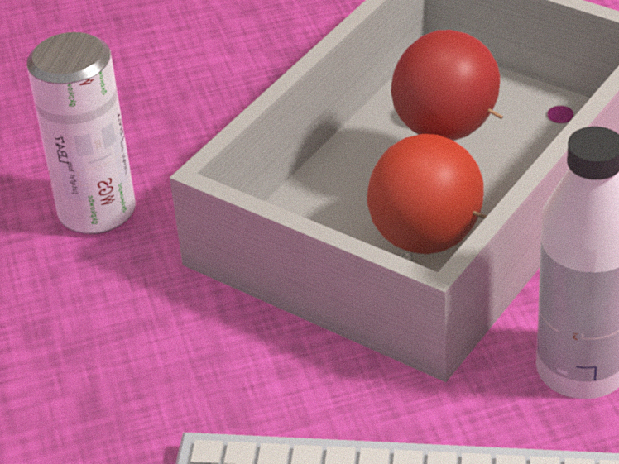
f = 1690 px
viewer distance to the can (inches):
42.2
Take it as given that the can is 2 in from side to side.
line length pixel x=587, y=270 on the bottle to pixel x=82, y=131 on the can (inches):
13.1
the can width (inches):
2
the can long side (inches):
5.4
